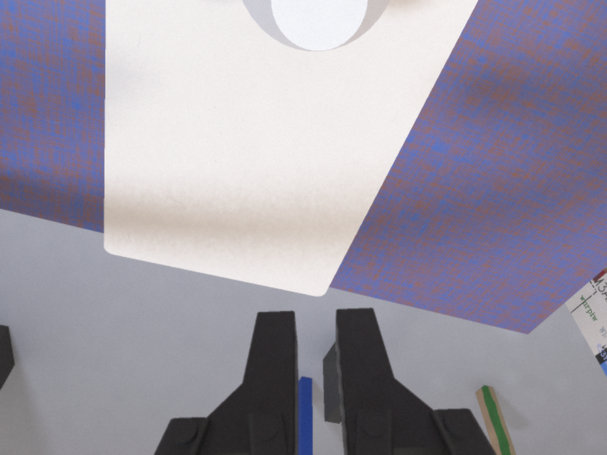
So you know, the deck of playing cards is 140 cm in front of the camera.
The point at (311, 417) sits 217.9 cm from the camera.
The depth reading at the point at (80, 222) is 42.5 cm.
